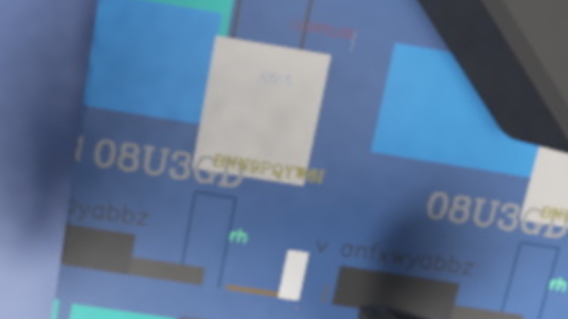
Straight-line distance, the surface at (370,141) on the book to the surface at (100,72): 6 cm.
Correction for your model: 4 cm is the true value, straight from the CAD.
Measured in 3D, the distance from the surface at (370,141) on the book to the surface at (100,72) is 4 cm.
